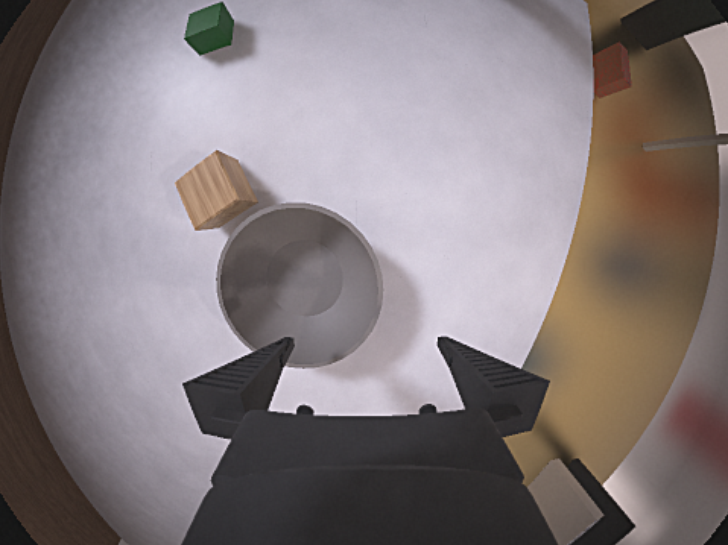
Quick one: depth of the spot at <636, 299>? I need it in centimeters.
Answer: approx. 118.7 centimetres
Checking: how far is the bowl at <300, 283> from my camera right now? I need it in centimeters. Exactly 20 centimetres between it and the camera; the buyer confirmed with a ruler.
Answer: 20 centimetres
